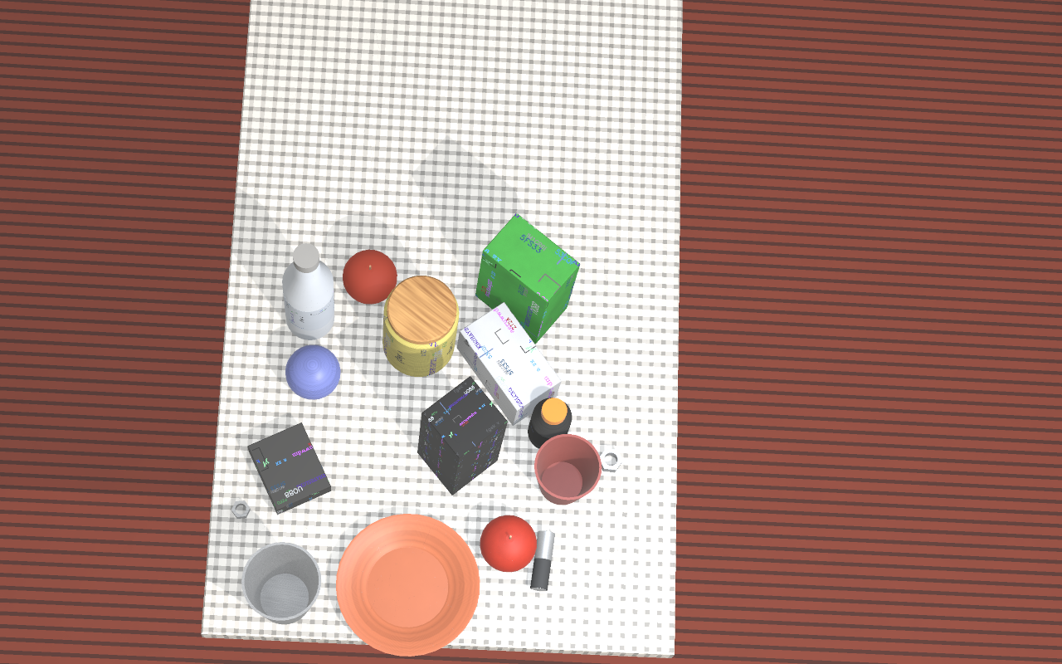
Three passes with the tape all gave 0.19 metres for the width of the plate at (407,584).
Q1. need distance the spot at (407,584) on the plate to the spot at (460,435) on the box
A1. 0.27 metres

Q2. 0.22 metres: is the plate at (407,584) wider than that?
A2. No

